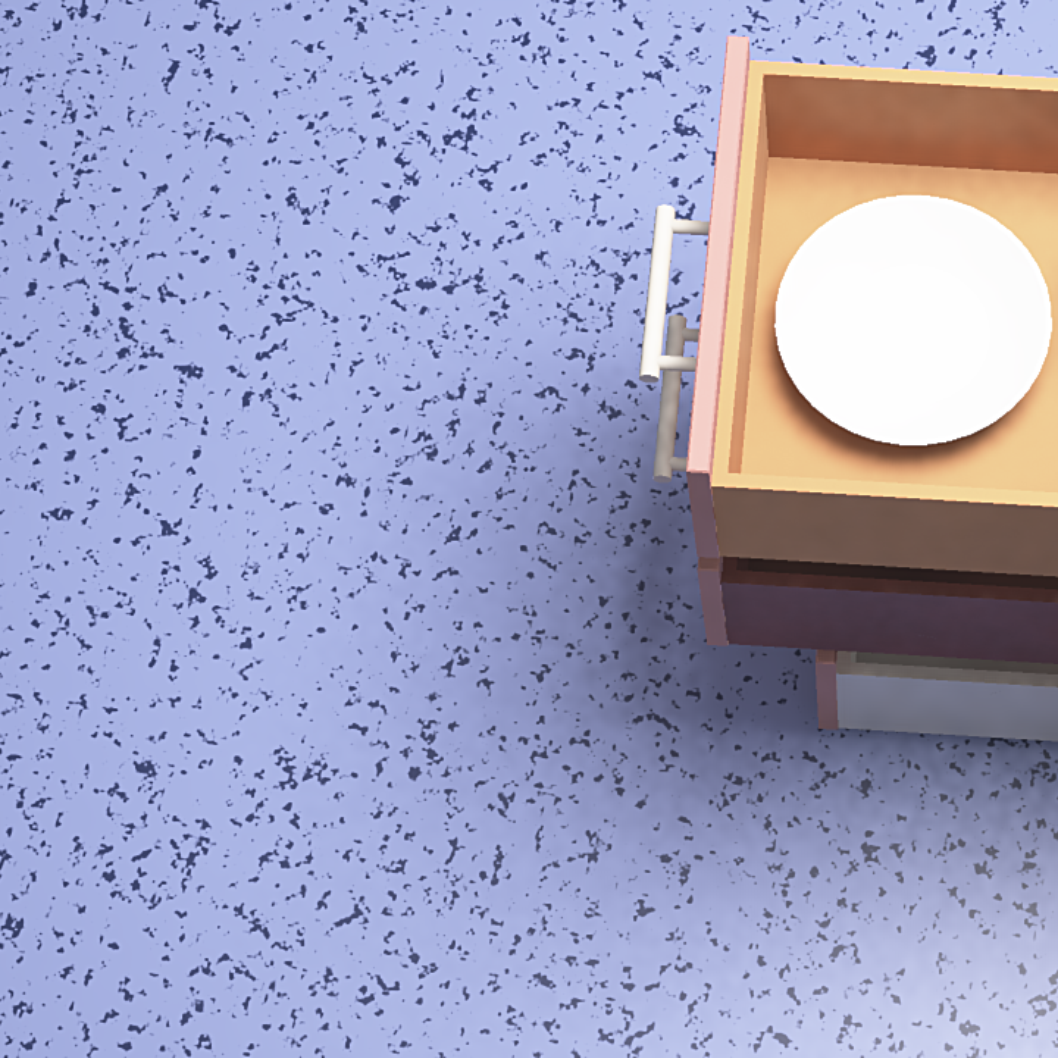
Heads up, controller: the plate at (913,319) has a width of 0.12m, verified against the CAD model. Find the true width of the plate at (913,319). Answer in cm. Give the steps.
Real size ≈ 12.0 cm, as given
There's nothing to calculate: the width is 12.0 cm.
